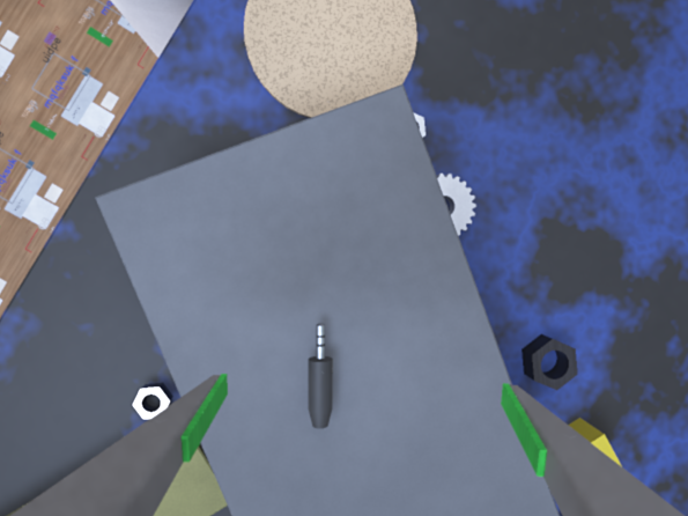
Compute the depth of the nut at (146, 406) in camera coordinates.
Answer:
about 0.266 m
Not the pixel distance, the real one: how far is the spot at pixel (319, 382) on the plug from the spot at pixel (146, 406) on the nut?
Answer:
about 0.126 m
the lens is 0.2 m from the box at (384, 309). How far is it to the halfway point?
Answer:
0.1 m
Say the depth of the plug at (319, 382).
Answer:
about 0.19 m
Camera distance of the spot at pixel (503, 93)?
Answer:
about 0.274 m
